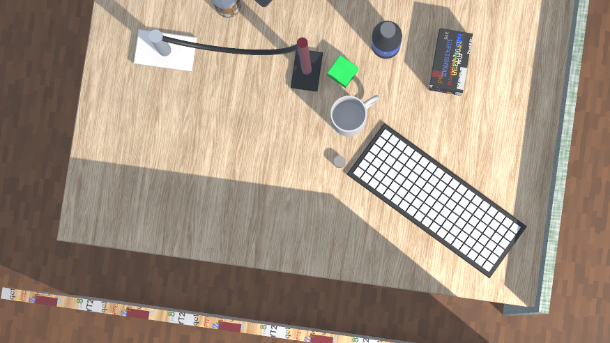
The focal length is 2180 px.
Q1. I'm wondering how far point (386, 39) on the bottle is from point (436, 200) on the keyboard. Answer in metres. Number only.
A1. 0.37

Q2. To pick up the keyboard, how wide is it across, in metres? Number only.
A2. 0.13

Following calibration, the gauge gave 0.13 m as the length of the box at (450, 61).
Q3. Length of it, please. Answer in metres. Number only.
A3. 0.13

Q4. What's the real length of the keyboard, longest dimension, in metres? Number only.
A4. 0.36

